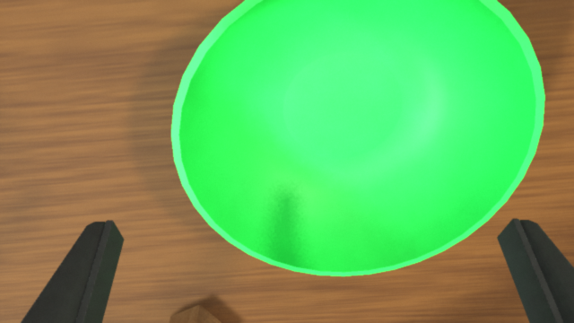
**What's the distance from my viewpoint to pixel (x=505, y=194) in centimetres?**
17.4 centimeters.

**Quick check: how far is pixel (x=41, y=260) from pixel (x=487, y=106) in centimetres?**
27.2 centimeters.

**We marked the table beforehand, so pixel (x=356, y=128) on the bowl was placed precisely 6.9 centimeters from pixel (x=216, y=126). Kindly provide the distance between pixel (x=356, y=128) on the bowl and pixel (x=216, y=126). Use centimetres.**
6.9 centimeters.

